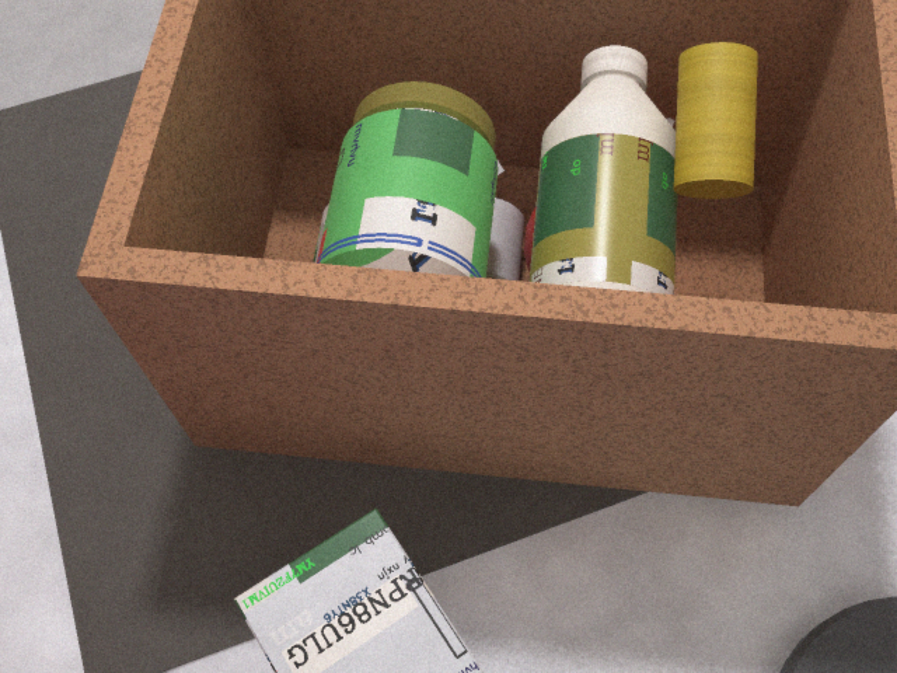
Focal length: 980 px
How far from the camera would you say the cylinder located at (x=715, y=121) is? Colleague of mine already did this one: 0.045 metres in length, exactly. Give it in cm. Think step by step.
Real span ~ 4.5 cm (your figure)
Endpoints: (713, 198), (718, 43)
Span in pixels = sqrt((718 - 713)**2 + (198 - 43)**2) = 155 px
Depth = focal length * real span / span in pixels = 980 * 4.5 / 155 = 28.5 cm
